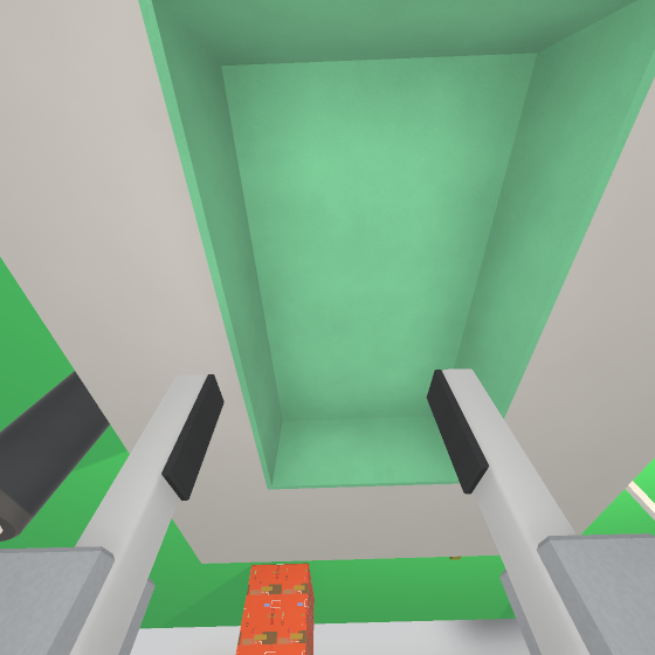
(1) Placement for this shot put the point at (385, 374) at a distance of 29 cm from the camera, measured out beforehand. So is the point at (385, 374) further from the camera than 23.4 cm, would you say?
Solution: Yes.
